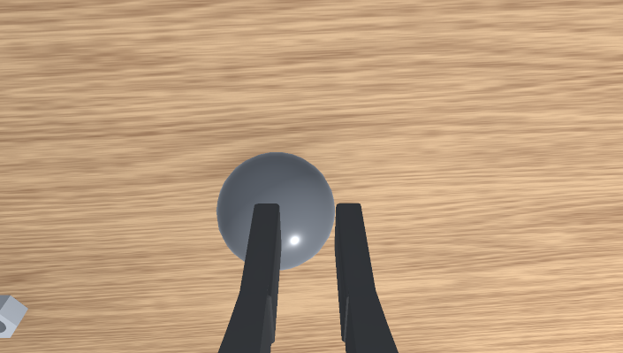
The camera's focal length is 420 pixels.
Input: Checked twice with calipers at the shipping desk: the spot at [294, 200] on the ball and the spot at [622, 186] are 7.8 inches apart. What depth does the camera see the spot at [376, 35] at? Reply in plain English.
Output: The z-distance from the camera to the spot at [376, 35] is 7.3 inches.
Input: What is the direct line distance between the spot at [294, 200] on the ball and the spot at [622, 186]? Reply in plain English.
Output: Straight-line distance, the spot at [294, 200] on the ball to the spot at [622, 186]: 7.8 inches.
